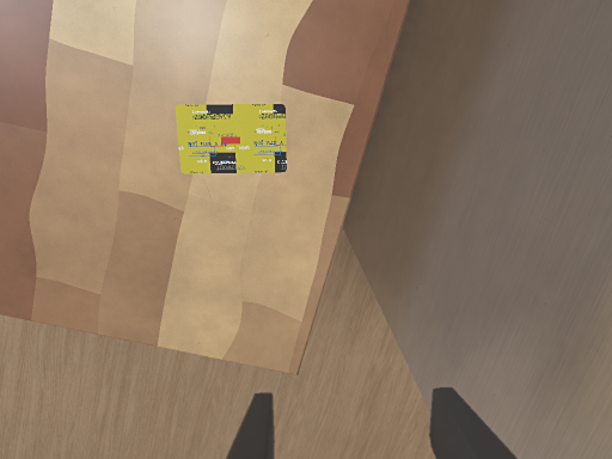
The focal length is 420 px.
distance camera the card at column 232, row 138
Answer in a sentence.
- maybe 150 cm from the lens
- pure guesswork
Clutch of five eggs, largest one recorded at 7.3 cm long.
Along the camera's viewing axis, the card at column 232, row 138 is 33.5 cm out.
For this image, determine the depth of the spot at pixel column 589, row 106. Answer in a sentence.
The scene depth at the spot at pixel column 589, row 106 is 30.1 cm.
